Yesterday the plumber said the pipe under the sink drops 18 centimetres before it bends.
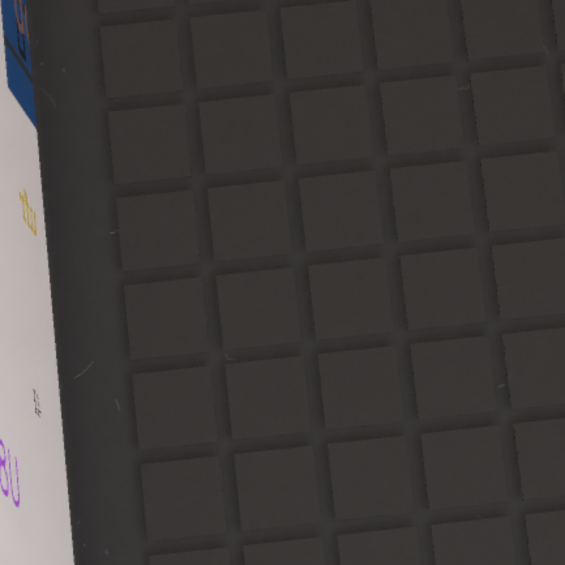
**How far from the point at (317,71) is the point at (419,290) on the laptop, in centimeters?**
5 centimetres

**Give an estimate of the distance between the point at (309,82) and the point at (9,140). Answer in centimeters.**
7 centimetres

